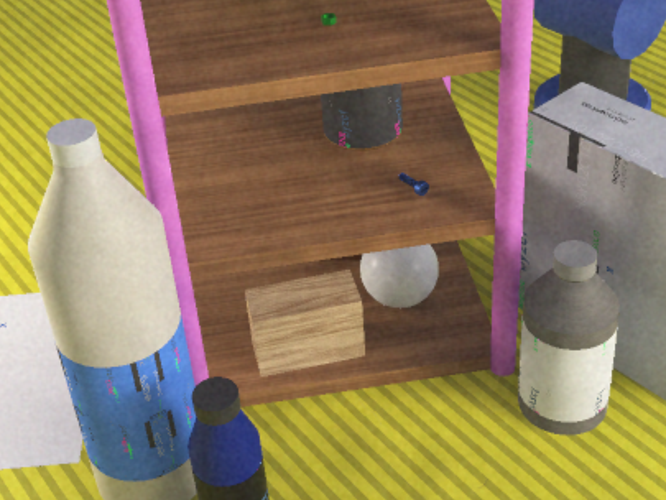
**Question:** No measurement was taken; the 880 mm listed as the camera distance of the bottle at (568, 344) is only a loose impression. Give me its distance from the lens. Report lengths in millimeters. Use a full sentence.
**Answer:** Seen from the camera, the bottle at (568, 344) lies at a depth of 794 mm.

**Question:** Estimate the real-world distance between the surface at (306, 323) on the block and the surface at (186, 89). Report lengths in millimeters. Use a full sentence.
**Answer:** A string stretched from the surface at (306, 323) on the block to the surface at (186, 89) would measure 243 mm.

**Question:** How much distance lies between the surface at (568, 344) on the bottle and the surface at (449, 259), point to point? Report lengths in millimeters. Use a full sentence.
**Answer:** Taking depth into account, the surface at (568, 344) on the bottle and the surface at (449, 259) are 223 mm apart.

